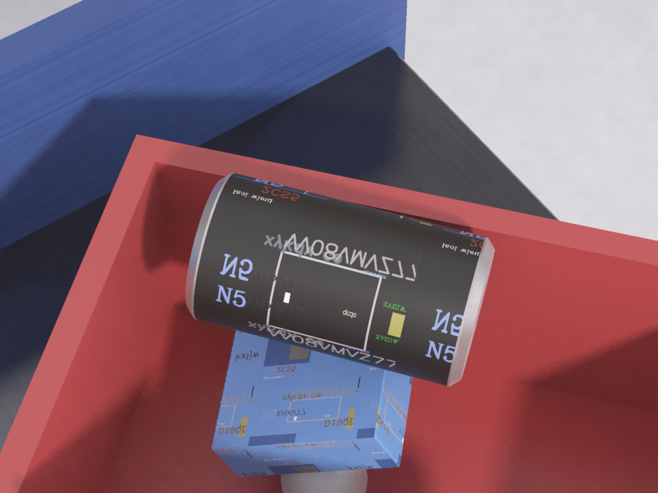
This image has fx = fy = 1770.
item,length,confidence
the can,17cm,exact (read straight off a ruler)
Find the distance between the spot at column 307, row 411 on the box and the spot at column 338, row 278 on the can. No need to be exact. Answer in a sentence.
The vector from the spot at column 307, row 411 on the box to the spot at column 338, row 278 on the can has a length of 11cm.

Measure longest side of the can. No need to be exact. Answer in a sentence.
The overall length of the can works out to 17cm.

